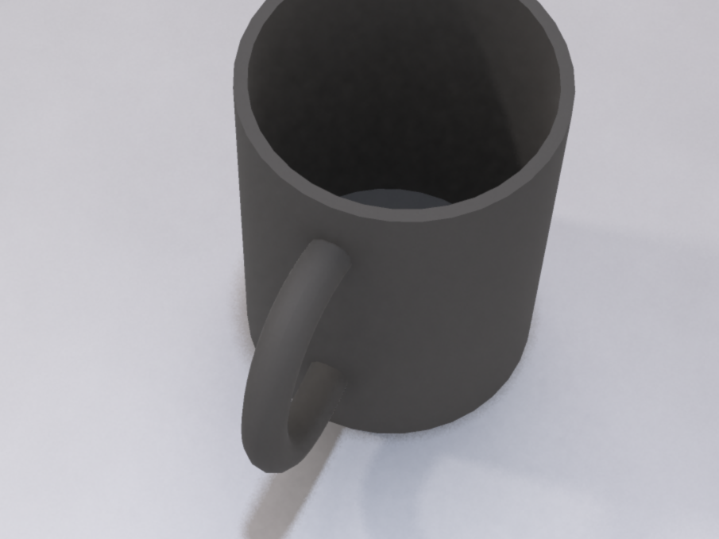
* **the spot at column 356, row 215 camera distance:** 15 inches
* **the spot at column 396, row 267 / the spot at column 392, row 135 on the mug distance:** 3.3 inches
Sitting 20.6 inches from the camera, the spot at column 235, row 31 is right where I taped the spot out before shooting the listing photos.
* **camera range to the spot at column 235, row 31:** 20.6 inches
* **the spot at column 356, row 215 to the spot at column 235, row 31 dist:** 6.2 inches
